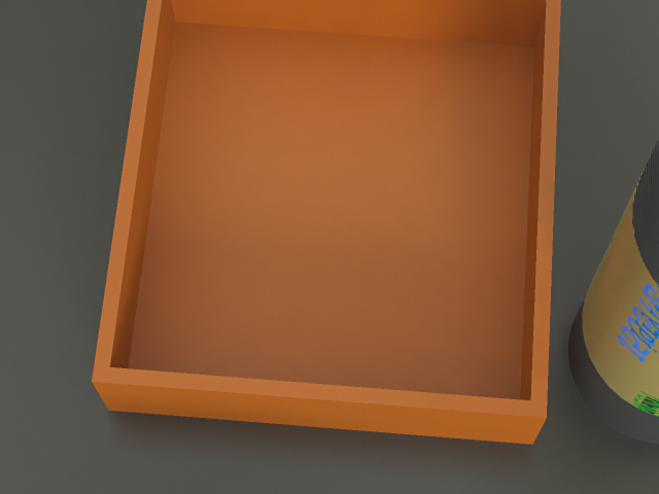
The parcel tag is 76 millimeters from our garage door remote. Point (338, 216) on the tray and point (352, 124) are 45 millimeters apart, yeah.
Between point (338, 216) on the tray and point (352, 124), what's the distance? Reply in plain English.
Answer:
45 millimeters
